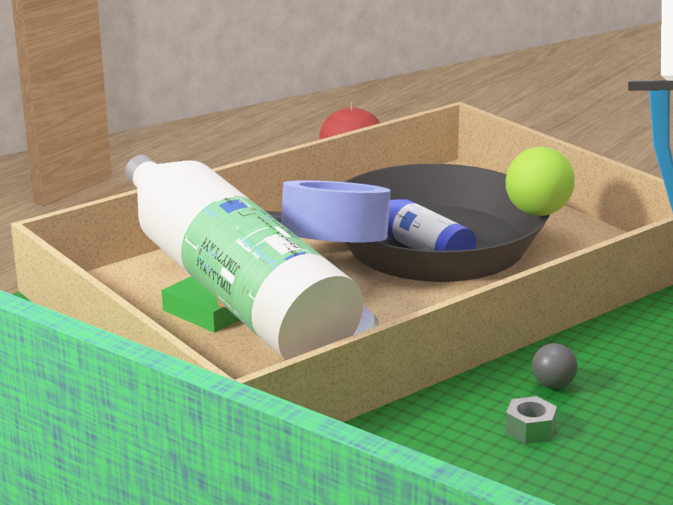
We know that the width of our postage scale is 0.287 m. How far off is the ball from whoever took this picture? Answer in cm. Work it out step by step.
True size ≈ 3.9 cm
Endpoints: (532, 366), (577, 366)
Size in pixels = 577 − 532 = 45 px
Focal length ≈ 1360 px
Distance from the camera = focal length × true size / size in pixels = 1360 × 3.9 / 45 = 117.9 cm
